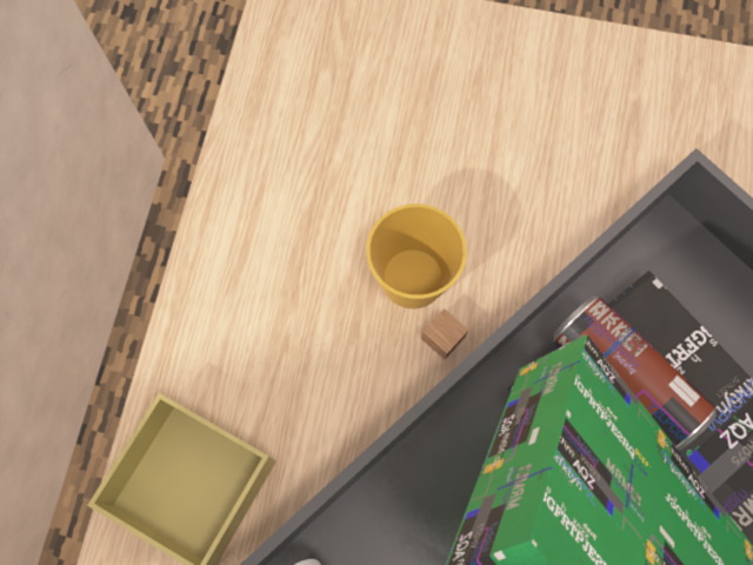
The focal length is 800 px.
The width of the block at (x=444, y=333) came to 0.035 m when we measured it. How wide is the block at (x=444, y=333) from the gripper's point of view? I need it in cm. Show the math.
Actual span = 3.5 cm, as given
No estimate is needed, so the answer is 3.5 cm.
